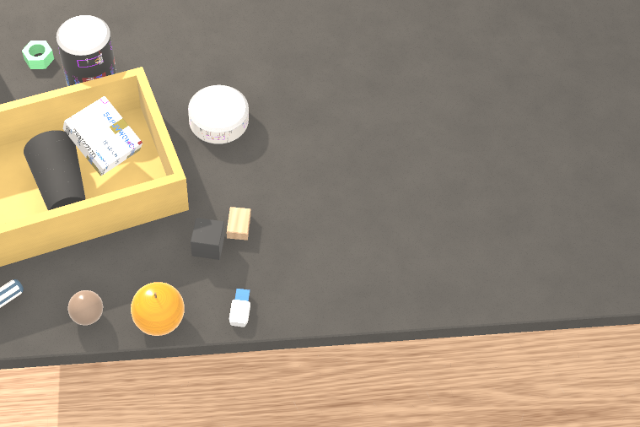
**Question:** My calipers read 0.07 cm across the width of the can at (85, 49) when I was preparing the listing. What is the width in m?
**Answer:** I think there's been a mix-up: it looks like 0.07 metres, not 0.07 cm.

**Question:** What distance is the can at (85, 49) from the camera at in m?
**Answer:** 1.38 metres

